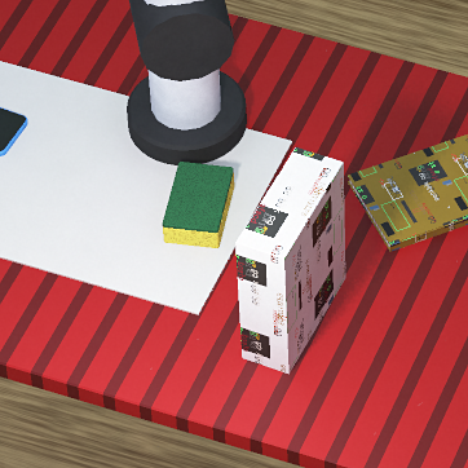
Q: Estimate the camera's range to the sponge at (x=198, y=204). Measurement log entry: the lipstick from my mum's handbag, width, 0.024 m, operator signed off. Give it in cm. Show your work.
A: Physical size ~ 7.0 cm
Opposite edges: (170, 197), (226, 211)
Size in the image = sqrt((226 - 170)**2 + (211 - 197)**2) = 58 px
Focal length ~ 3110 px
Depth = focal length * physical size / size in the image = 3110 * 7.0 / 58 = 375.3 cm
